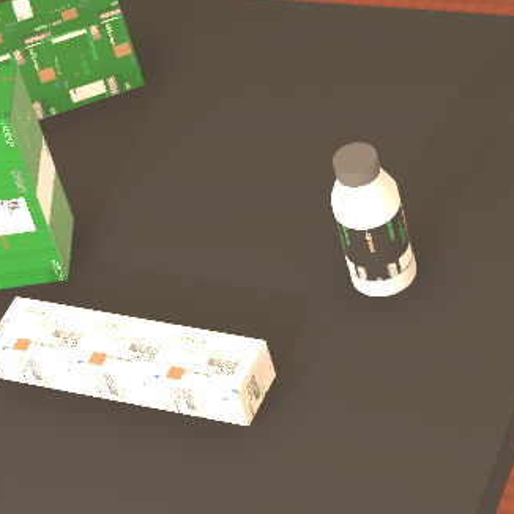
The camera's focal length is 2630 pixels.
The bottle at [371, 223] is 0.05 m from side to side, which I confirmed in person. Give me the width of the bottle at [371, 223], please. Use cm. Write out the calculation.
Actual span = 5.0 cm (as stated)
There's nothing to calculate: the width is 5.0 cm.
